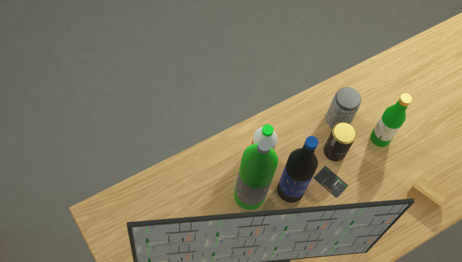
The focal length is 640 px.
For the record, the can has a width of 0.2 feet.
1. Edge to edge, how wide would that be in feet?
0.2 feet
